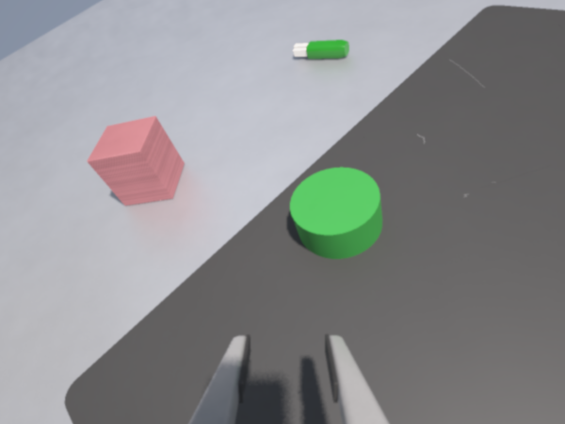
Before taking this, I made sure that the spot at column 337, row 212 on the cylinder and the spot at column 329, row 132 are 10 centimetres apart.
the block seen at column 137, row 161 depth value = 24 centimetres
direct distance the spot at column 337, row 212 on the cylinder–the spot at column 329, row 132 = 10 centimetres
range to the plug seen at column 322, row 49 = 33 centimetres
